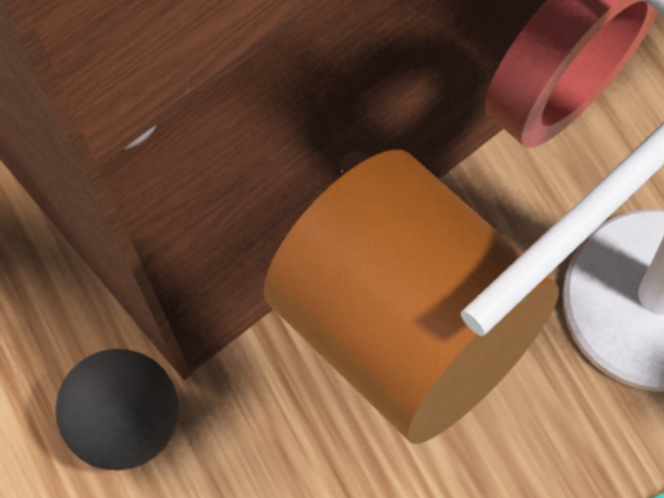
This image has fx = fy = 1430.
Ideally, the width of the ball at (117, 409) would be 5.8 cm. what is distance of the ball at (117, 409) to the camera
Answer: Somewhere near 75.4 cm.
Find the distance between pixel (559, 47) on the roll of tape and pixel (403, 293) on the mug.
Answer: I'd say 19 cm.
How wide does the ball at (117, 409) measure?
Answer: Something like 6.5 cm.
